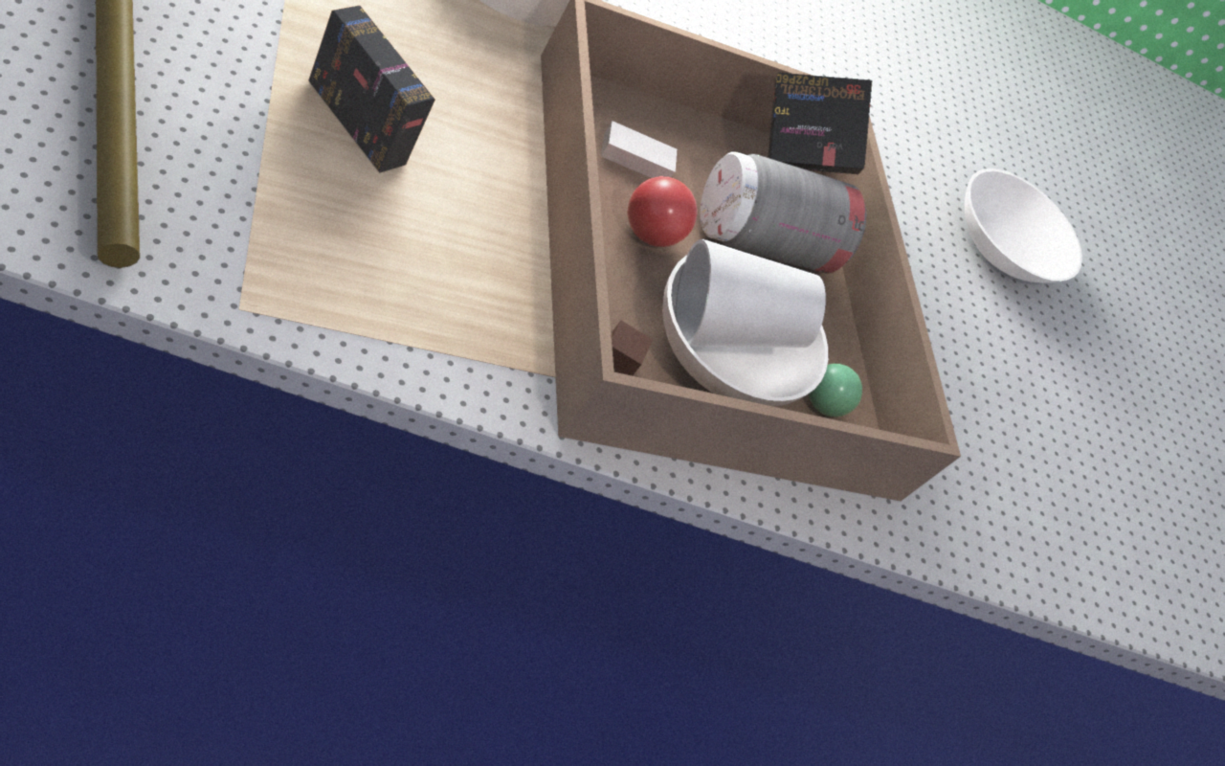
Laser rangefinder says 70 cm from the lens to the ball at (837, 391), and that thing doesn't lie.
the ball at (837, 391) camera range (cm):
70
